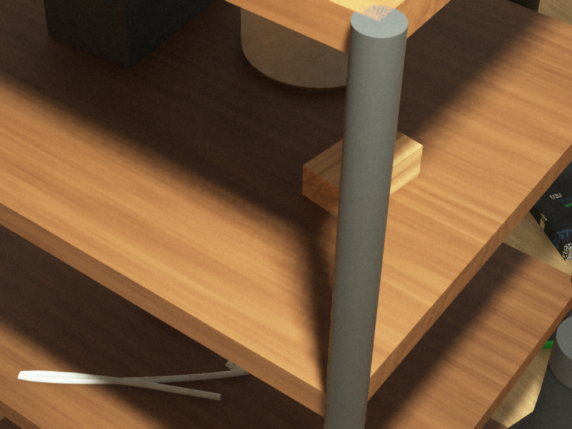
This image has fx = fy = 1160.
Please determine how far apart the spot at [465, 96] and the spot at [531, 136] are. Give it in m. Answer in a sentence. The segment joining the spot at [465, 96] and the spot at [531, 136] has a length of 0.039 m.
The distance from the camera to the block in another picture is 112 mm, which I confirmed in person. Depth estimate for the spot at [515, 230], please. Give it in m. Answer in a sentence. Measured from the camera, the spot at [515, 230] is 0.975 m away.
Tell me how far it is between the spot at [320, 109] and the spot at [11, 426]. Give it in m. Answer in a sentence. A straight line from the spot at [320, 109] to the spot at [11, 426] would be 0.39 m long.
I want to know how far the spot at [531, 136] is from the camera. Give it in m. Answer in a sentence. Relative to the camera, the spot at [531, 136] sits at a depth of 0.527 m.
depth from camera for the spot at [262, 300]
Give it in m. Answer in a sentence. Along the camera's viewing axis, the spot at [262, 300] is 0.452 m out.
